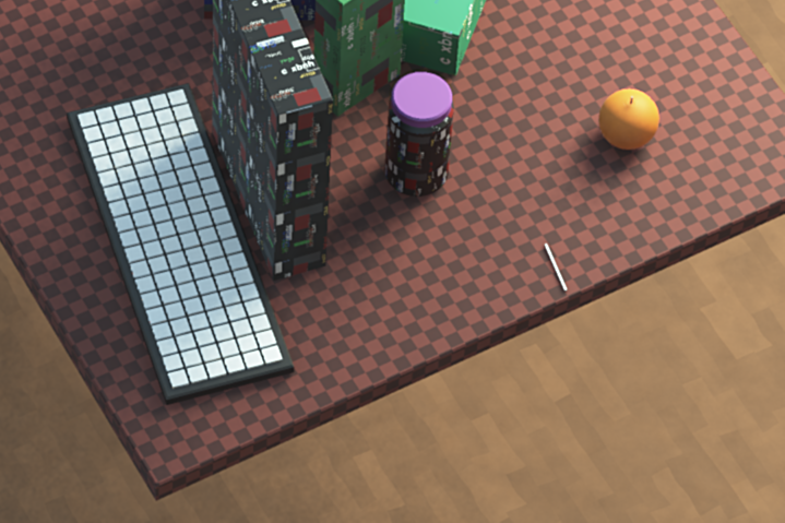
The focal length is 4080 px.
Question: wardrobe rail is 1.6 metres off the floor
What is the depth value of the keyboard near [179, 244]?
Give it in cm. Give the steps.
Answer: True size ≈ 12.9 cm
Endpoints: (118, 264), (239, 222)
Size in pixels = √((239 − 118)² + (264 − 222)²) = 128 px
Distance = focal length × true size ÷ size in pixels = 4080 × 12.9 ÷ 128 = 411.2 cm
